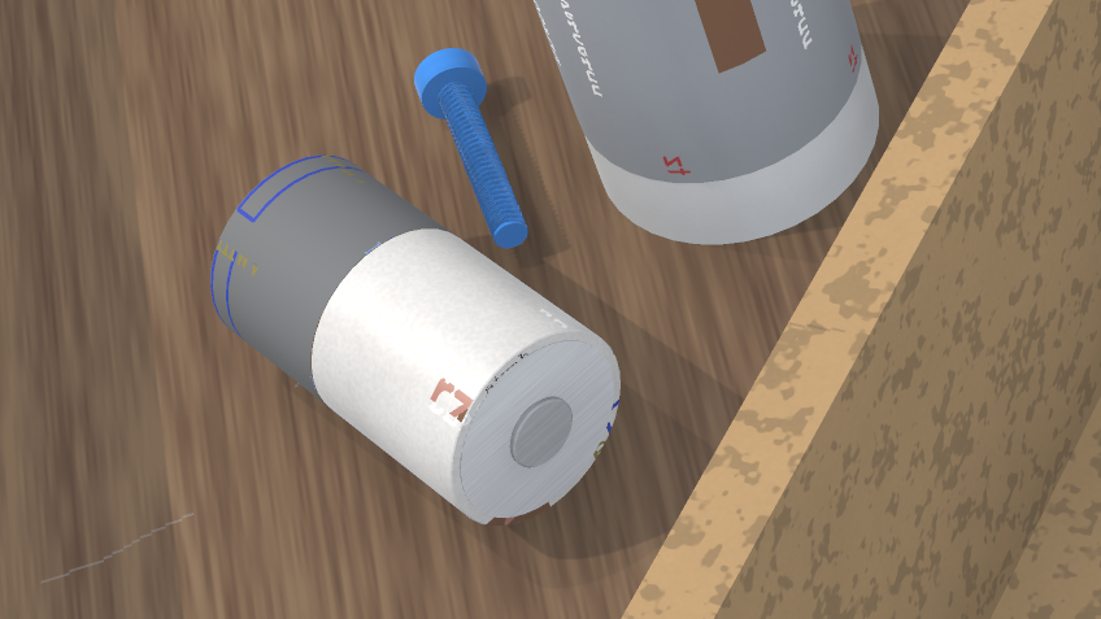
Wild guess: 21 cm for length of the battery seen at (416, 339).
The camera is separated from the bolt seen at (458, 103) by 57.9 cm.
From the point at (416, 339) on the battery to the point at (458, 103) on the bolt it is 7.5 cm.
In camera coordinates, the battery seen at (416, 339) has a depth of 51.3 cm.
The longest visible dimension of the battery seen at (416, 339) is 6.8 cm.
